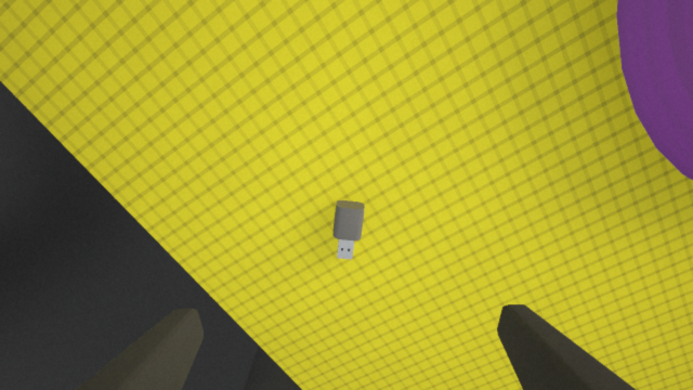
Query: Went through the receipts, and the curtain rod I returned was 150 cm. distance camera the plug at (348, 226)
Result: Somewhere near 14.8 cm.
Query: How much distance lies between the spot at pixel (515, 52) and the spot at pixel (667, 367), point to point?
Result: I get 23 cm.
